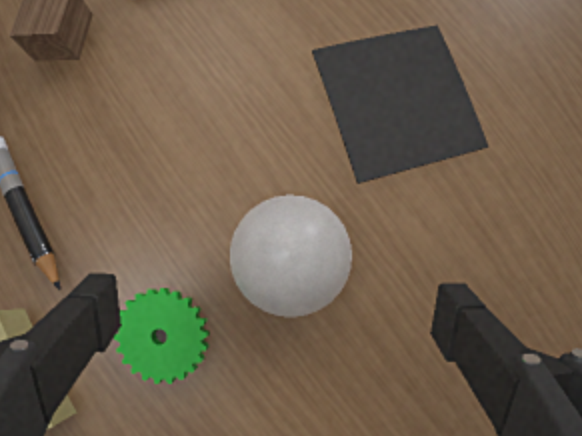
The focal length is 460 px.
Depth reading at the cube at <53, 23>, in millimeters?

222 millimeters

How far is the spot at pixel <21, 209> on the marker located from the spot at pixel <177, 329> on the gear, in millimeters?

113 millimeters

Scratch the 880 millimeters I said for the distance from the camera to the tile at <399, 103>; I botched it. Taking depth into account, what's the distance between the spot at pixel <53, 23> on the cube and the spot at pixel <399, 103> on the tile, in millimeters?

207 millimeters

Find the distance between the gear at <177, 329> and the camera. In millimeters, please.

224 millimeters

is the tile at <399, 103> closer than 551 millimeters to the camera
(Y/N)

Y

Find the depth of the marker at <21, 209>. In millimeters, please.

228 millimeters

